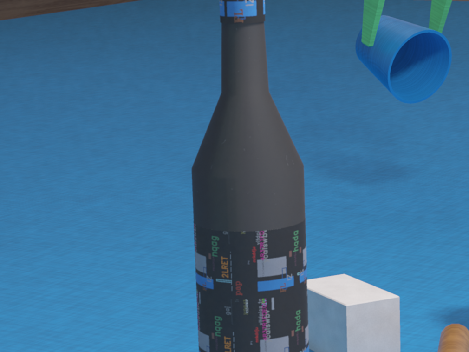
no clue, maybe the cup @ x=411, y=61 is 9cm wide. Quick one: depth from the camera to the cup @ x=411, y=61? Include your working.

Real size ≈ 9.9 cm
Opposite edges: (379, 24), (439, 87)
Size in pixels = sqrt((439 - 379)^2 + (87 - 24)^2) = 87 px
Focal length ≈ 1660 px
Distance = focal length * real size / size in pixels = 1660 * 9.9 / 87 = 188.9 cm
